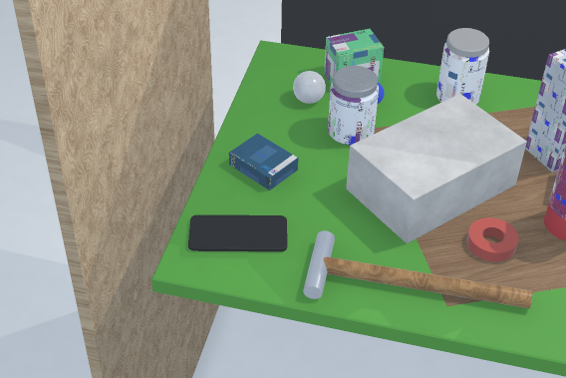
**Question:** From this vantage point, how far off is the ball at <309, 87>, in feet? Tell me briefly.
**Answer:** Estimated at 5.2 ft.

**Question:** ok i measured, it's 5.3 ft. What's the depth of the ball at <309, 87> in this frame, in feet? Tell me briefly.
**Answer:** 5.3 ft, as you mentioned.

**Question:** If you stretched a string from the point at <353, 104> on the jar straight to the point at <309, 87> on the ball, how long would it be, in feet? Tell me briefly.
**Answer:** Straight line: 0.4 ft.

